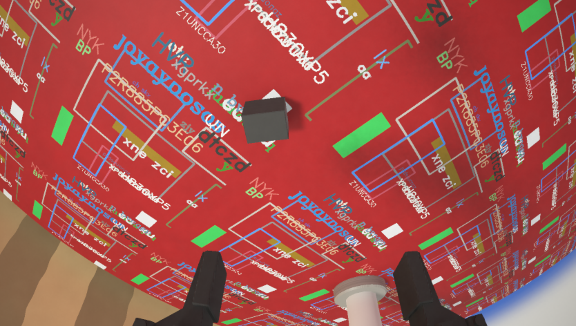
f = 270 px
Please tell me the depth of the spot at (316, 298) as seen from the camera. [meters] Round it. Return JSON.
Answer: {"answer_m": 0.44}
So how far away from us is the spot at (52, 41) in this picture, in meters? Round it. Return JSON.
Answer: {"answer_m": 0.17}
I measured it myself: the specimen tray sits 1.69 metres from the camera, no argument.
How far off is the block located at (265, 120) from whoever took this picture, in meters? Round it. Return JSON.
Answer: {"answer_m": 0.2}
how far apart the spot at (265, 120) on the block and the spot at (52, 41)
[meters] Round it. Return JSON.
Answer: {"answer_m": 0.22}
